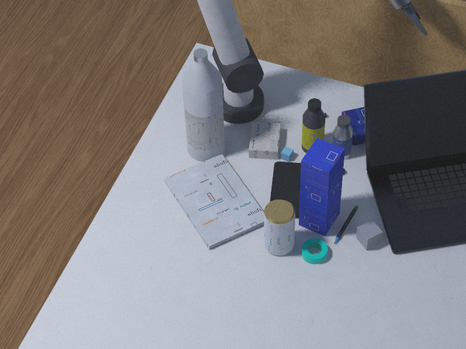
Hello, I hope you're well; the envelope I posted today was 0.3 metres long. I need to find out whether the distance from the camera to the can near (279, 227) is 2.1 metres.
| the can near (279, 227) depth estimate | 2.5 metres |
